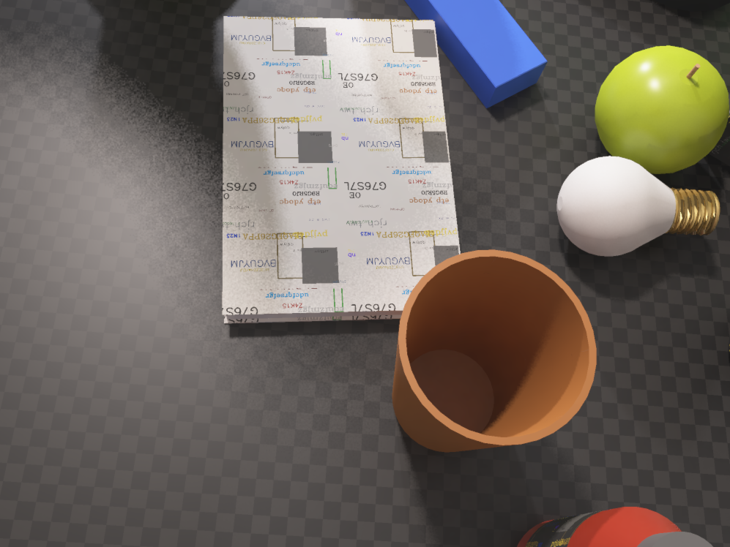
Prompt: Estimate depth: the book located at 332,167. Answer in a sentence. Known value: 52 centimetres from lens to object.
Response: Along the camera's viewing axis, the book located at 332,167 is 52 centimetres out.

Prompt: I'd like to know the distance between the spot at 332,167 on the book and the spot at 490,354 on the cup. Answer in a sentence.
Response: Measured in 3D, the distance from the spot at 332,167 on the book to the spot at 490,354 on the cup is 16.2 centimetres.

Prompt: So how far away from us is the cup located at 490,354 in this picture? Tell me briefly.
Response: The cup located at 490,354 sits 47.6 centimetres from the camera.

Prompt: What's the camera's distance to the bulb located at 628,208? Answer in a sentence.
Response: The camera sees the bulb located at 628,208 at a depth of 48.2 centimetres.

